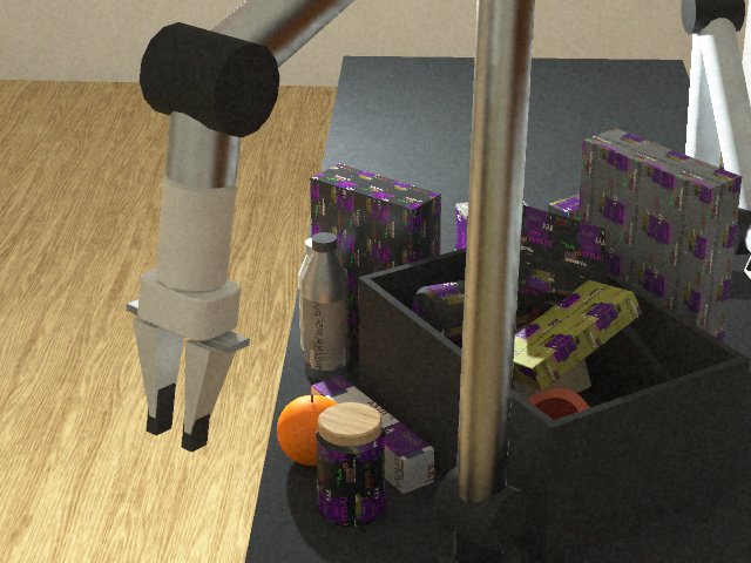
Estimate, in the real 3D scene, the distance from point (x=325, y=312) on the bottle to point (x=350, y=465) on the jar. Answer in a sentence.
I'd say 0.31 metres.
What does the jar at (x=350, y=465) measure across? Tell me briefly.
Roughly 0.07 metres.
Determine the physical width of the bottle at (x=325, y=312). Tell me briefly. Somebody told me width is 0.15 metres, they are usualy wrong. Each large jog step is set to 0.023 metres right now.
Somewhere near 0.05 metres.
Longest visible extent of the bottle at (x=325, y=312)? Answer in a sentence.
I make the bottle at (x=325, y=312) about 0.19 metres.
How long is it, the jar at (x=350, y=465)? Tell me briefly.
0.13 metres.
